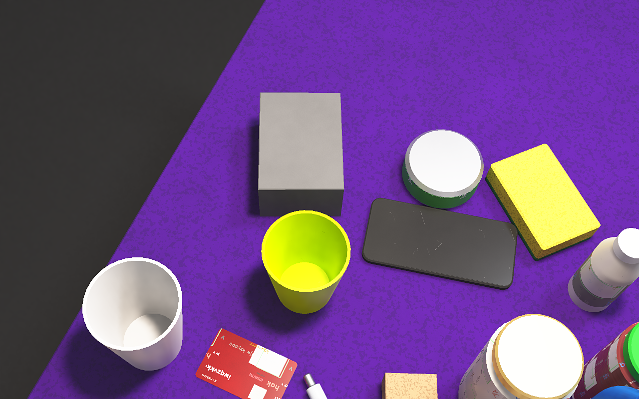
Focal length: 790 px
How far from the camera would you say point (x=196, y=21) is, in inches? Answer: Depth: 82.6 inches.
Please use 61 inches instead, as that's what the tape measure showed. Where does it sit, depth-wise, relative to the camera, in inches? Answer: That's 61 inches.
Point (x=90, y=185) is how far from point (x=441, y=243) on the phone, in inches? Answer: I get 35.6 inches.
